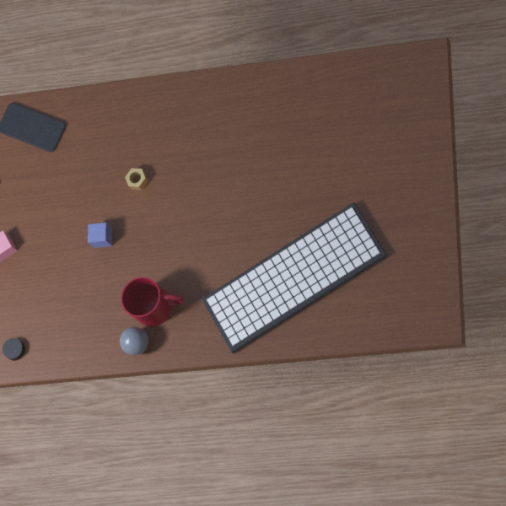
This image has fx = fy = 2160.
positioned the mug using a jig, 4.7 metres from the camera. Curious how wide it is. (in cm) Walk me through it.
Distance from the camera = 470.0 cm (given)
Endpoints: (123, 288), (169, 314)
Span in pixels = √((169 − 123)² + (314 − 288)²) = 53 px
Physical span = distance from the camera × span in pixels / focal length = 470.0 × 53 / 2160 = 11.5 cm
